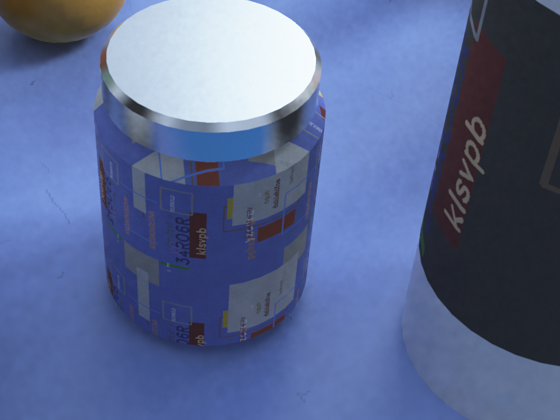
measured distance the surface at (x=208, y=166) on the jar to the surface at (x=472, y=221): 8 cm
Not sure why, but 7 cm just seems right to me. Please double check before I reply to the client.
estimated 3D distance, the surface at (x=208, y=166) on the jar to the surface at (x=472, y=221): 8 cm
